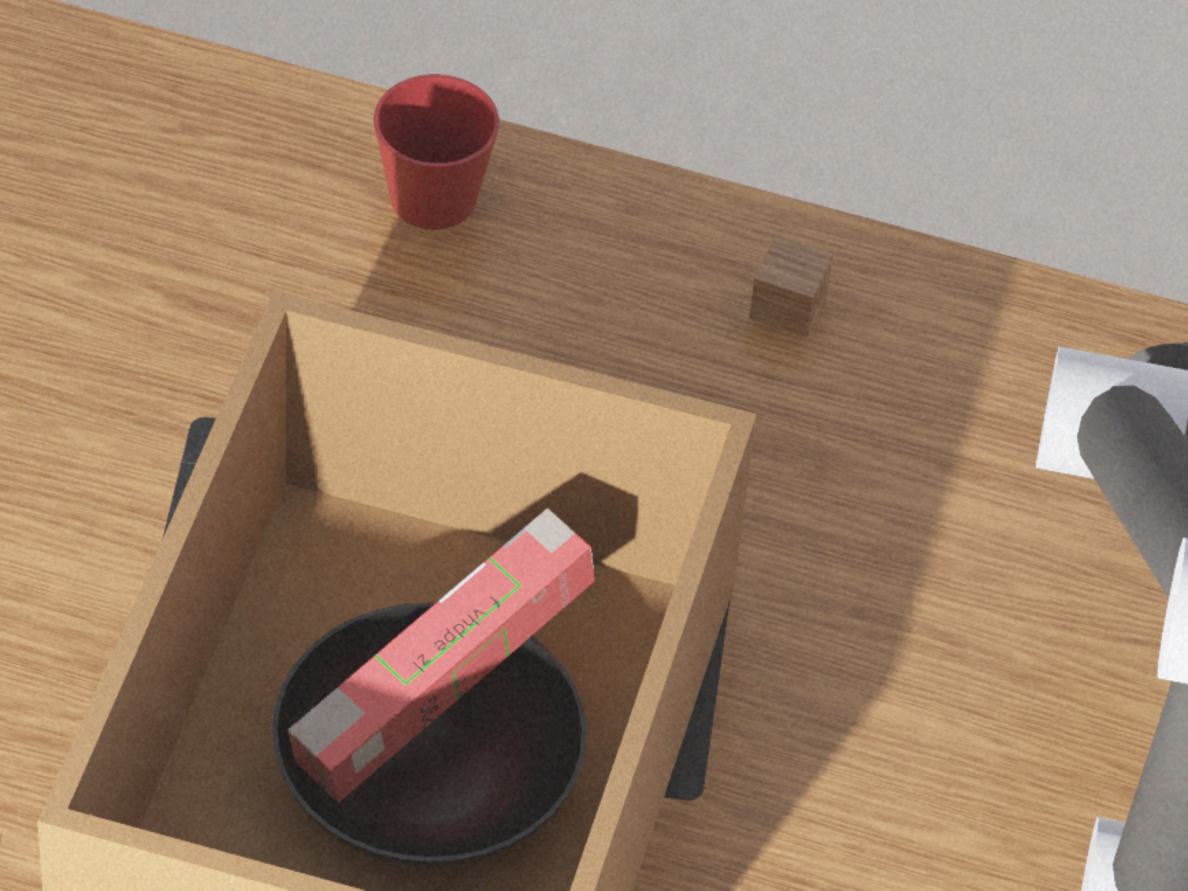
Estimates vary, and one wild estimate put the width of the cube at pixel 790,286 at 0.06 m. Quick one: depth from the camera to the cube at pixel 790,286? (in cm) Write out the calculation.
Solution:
Real size ≈ 4.8 cm
Edge pixels: (756, 275), (825, 297)
Apparent size = √((825 - 756)² + (297 - 275)²) = 72 px
Focal length ≈ 4430 px
Distance = focal length × real size / apparent size = 4430 × 4.8 / 72 = 295.3 cm
